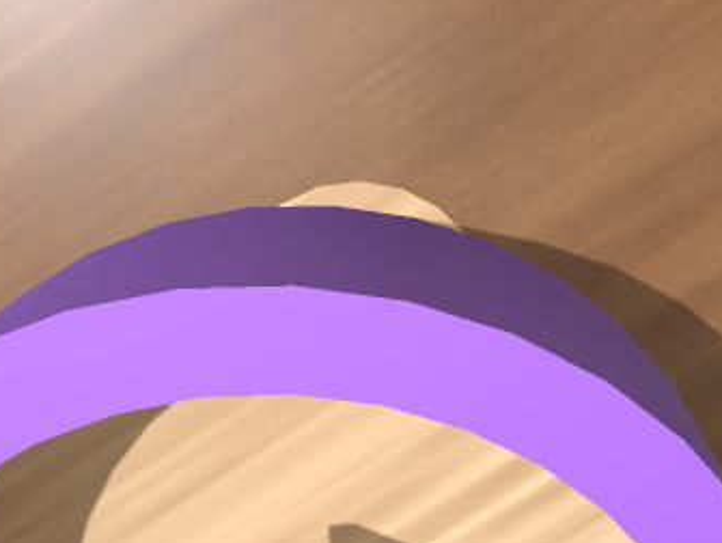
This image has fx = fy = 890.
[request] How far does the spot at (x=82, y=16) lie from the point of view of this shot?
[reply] About 8.4 cm.
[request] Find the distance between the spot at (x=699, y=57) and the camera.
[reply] About 8 cm.
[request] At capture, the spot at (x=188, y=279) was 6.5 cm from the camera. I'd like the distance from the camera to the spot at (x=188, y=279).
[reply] 6.5 cm.
